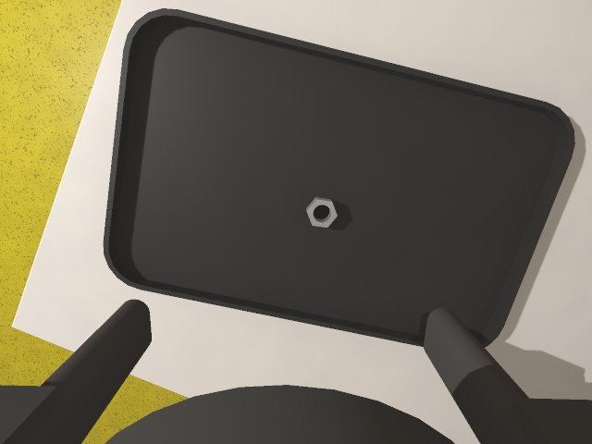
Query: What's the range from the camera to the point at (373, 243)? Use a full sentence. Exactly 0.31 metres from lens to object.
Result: The point at (373, 243) has a depth from the camera of 0.31 metres.
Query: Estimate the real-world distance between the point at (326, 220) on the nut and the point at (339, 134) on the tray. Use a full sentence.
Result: Between the point at (326, 220) on the nut and the point at (339, 134) on the tray, the distance is 0.07 metres.
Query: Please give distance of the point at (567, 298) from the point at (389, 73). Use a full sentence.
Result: The distance from the point at (567, 298) to the point at (389, 73) is 0.27 metres.
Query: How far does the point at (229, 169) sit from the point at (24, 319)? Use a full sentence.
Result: The 3D distance between the point at (24, 319) and the point at (229, 169) comes to 0.25 metres.
